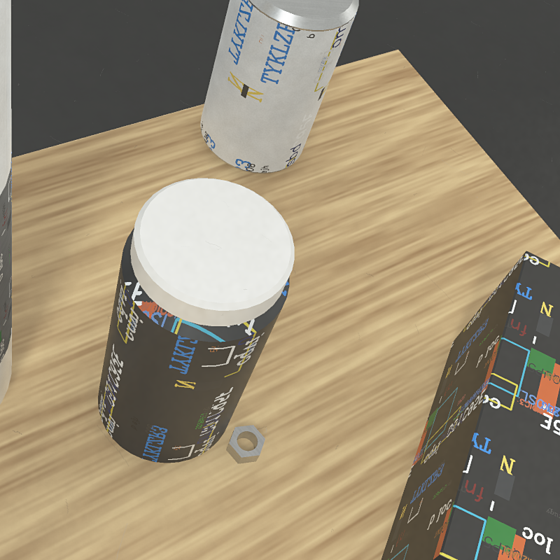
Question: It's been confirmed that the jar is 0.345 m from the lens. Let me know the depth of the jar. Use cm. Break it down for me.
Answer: Depth = 34.5 cm, as given
There's nothing to calculate: the depth is 34.5 cm.
